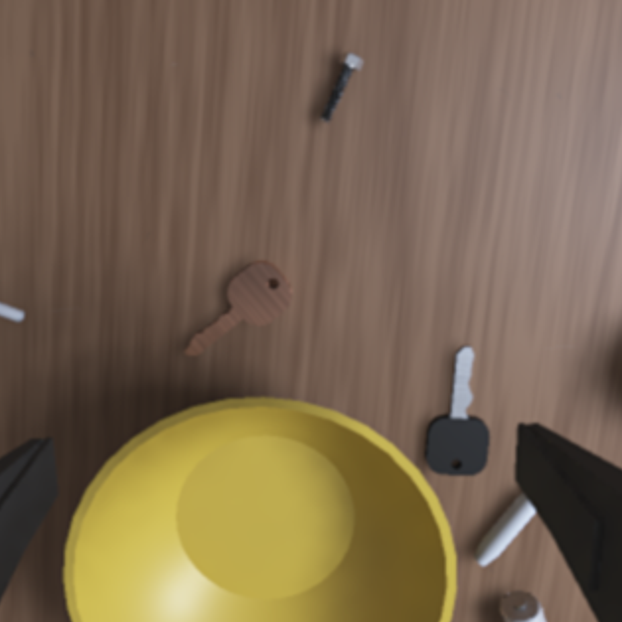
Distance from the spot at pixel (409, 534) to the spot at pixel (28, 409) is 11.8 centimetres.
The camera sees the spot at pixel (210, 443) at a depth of 17.4 centimetres.
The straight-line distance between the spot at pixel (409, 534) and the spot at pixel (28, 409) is 11.8 centimetres.
